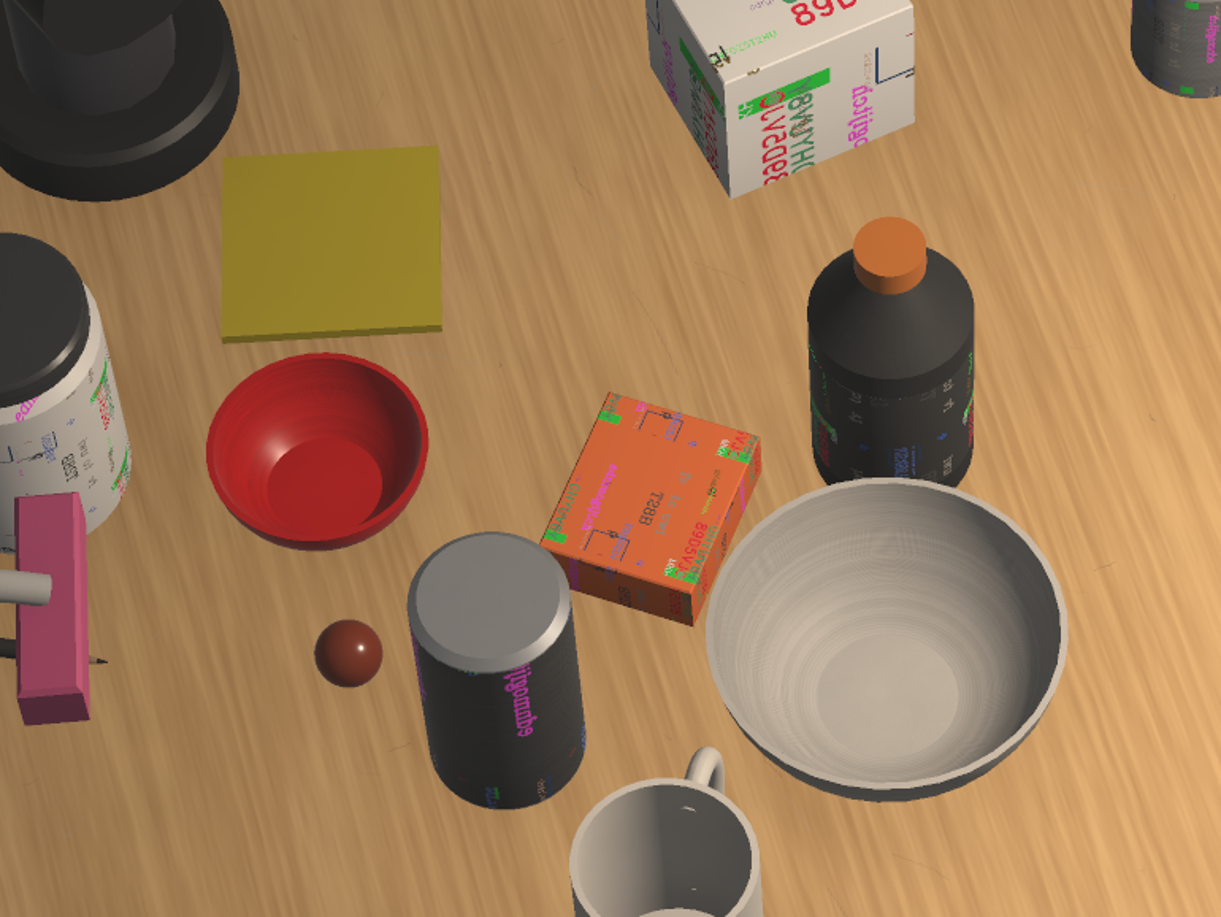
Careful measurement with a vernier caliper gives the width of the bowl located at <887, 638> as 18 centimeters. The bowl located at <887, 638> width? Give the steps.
Actual size = 18.0 cm (your figure)
Answer: 18.0 cm
